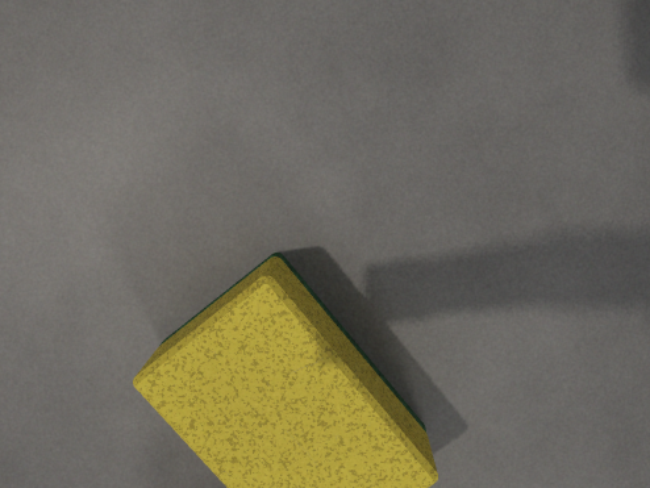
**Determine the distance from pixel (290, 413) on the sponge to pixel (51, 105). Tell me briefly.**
Measured in 3D, the distance from pixel (290, 413) on the sponge to pixel (51, 105) is 5 inches.

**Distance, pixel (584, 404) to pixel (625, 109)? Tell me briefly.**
The direct distance between pixel (584, 404) and pixel (625, 109) works out to 4.1 inches.

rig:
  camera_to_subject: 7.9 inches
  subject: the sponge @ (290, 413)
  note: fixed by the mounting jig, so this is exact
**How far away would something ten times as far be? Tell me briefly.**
It works out to 79 inches.

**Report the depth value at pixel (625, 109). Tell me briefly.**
The camera is separated from pixel (625, 109) by 8.5 inches.

